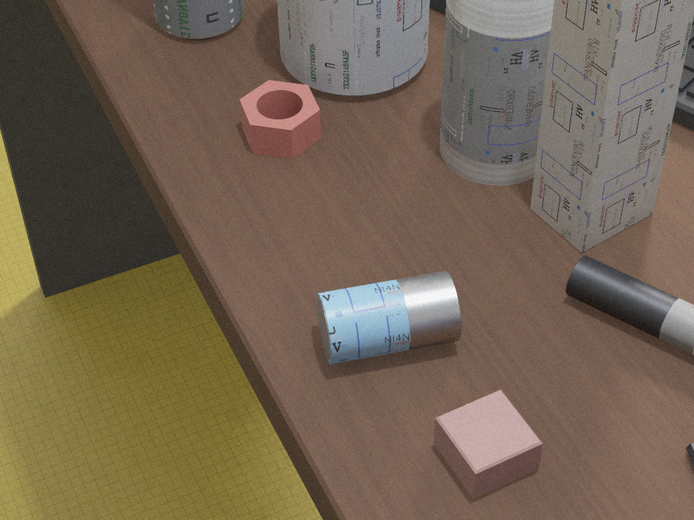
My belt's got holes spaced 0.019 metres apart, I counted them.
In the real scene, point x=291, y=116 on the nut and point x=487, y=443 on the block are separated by 0.253 metres, point to point.
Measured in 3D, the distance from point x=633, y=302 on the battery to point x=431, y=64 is 0.221 metres.
